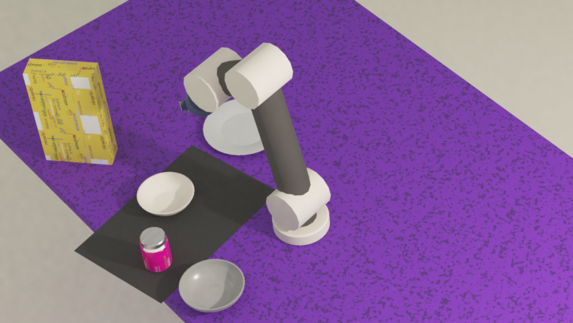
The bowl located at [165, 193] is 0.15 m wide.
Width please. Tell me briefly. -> According to the information above, 0.15 m.
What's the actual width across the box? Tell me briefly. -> 0.2 m wide.
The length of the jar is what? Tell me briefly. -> 0.11 m end to end.
